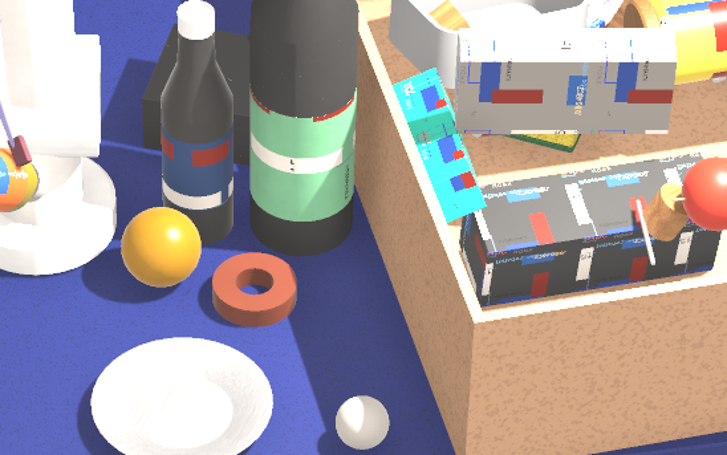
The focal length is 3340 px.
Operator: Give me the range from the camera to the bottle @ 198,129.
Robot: 274 cm
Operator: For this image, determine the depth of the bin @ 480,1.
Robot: 301 cm
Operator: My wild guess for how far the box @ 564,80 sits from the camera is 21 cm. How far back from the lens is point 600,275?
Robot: 279 cm
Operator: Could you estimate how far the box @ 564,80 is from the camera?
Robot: 272 cm
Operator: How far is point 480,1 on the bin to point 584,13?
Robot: 12 cm
